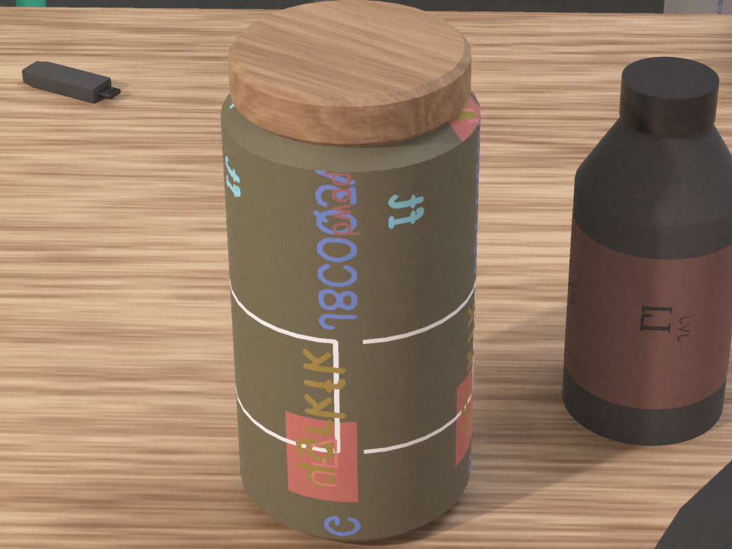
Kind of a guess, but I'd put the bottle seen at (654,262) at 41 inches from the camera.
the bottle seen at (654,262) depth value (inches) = 22
